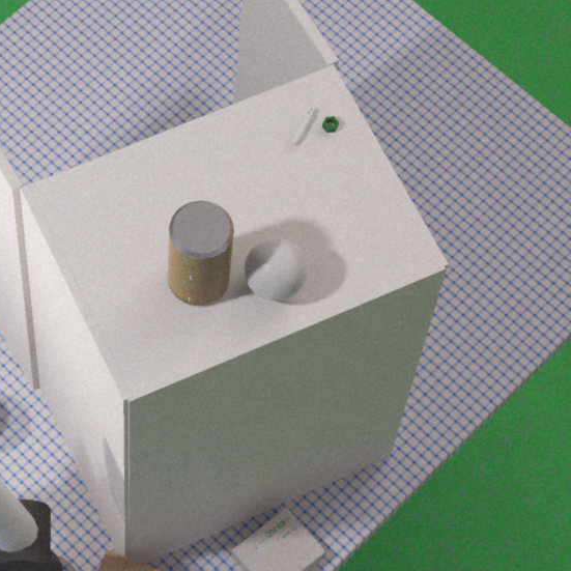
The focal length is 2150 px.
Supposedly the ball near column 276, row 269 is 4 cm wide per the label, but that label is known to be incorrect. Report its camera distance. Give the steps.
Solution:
True span ≈ 6.6 cm
Opposite edges: (253, 291), (298, 247)
Span in pixels = √((298 − 253)² + (291 − 247)²) = 63 px
Distance from the camera = focal length × true span ÷ span in pixels = 2150 × 6.6 ÷ 63 = 225.2 cm
